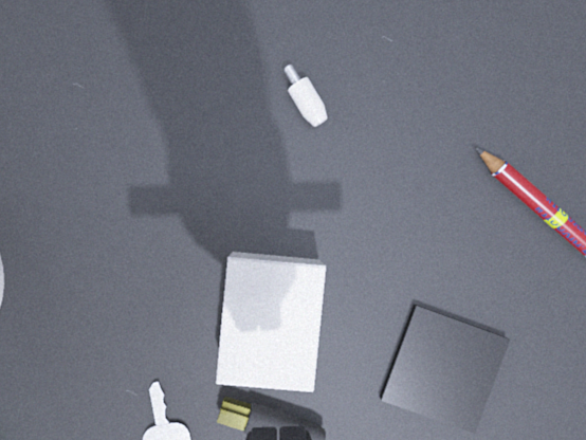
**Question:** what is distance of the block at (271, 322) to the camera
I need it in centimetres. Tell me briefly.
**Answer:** Close to 20.1 cm.

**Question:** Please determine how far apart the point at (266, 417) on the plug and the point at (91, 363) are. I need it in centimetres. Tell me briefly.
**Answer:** My estimate is 9.8 cm.

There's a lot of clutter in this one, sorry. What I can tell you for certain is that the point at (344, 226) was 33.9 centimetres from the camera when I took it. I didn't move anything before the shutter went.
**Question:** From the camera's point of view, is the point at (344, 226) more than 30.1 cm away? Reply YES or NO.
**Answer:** YES

